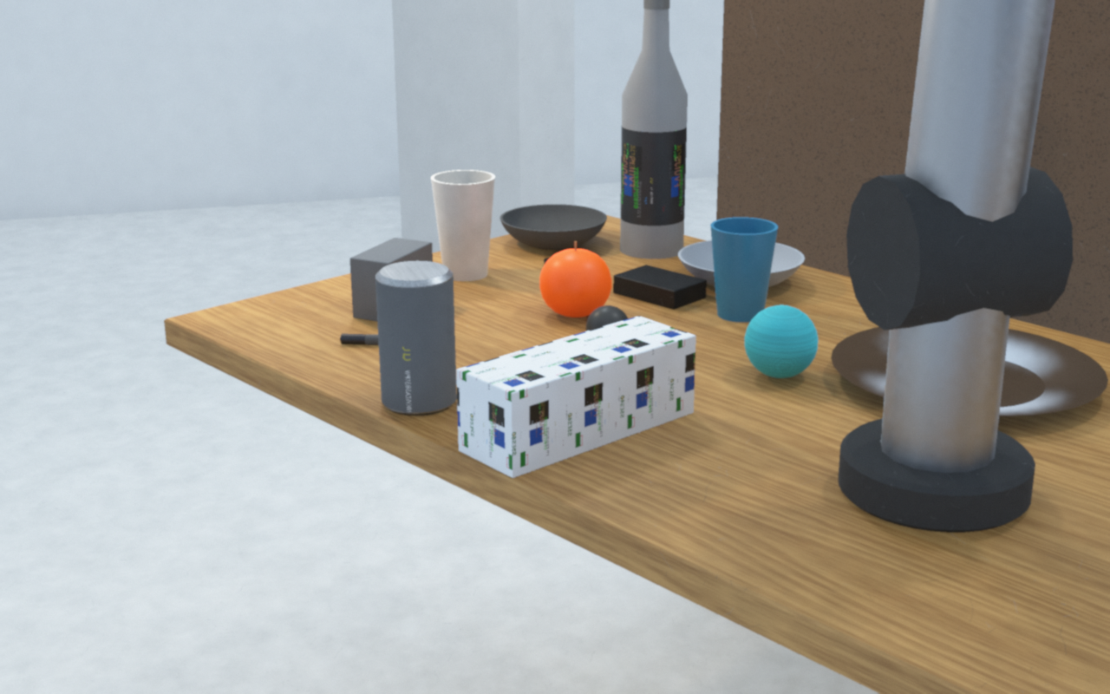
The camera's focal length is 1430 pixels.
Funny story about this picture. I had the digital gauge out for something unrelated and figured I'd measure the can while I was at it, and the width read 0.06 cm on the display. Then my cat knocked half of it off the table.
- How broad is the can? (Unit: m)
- That 0.06 cm doesn't fit this picture. I'd estimate 0.06m.
